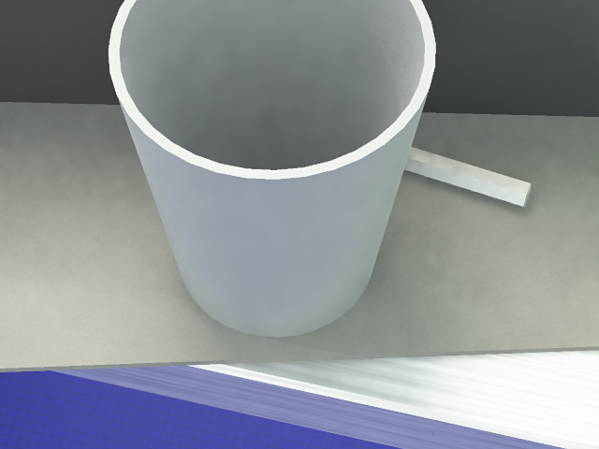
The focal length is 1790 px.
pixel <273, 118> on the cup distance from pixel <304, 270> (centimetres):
7.2
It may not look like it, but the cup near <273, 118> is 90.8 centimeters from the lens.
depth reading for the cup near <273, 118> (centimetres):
90.8
